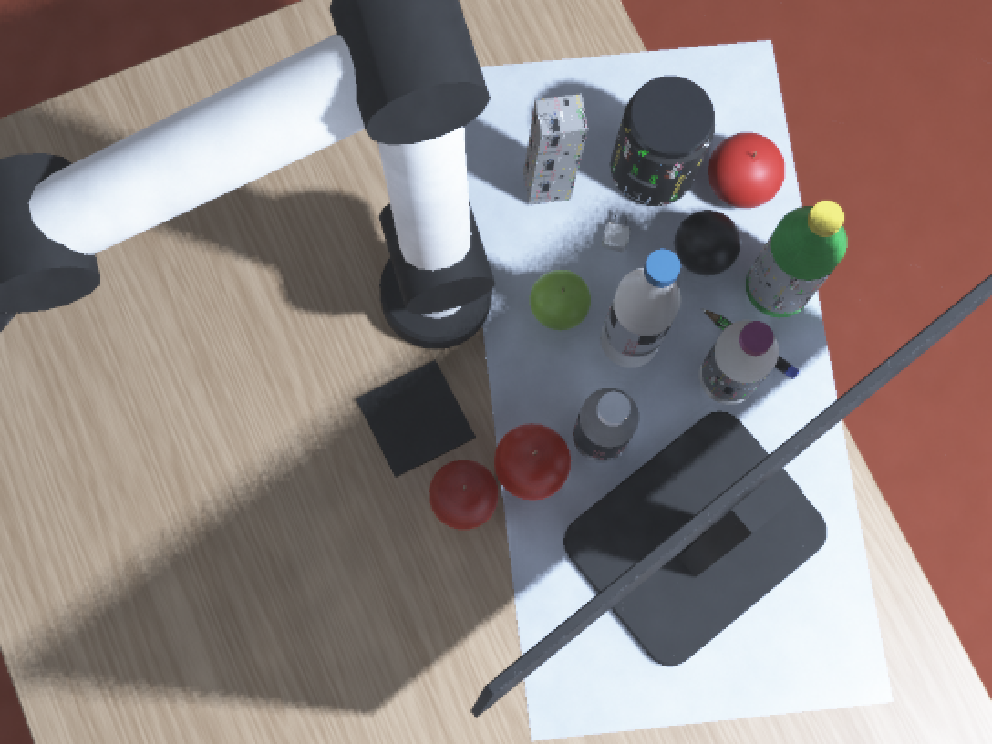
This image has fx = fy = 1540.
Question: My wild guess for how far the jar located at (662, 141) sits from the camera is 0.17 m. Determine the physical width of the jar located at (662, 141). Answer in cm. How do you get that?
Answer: Distance from the camera ≈ 149.0 cm
Edges: (622, 123), (703, 158)
Size in the image = sqrt((703 - 622)^2 + (158 - 123)^2) = 88 px
Actual size = distance from the camera * size in the image / focal length = 149.0 * 88 / 1540 = 8.5 cm
